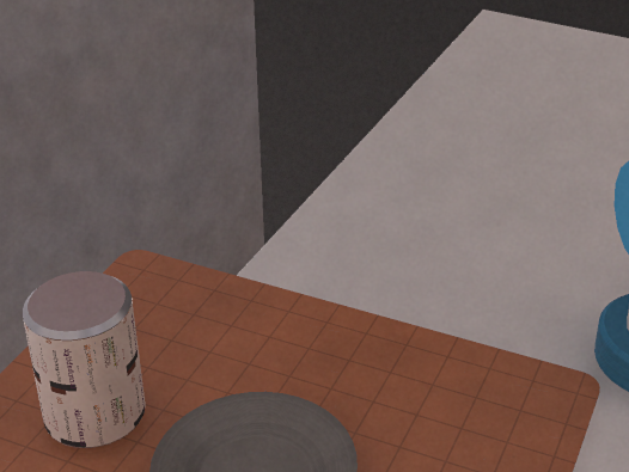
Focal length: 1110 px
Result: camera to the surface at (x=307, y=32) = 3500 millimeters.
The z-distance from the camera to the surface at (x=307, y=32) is 3500 millimeters.
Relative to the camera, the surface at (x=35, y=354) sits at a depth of 945 millimeters.
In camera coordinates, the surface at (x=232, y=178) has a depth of 2088 millimeters.
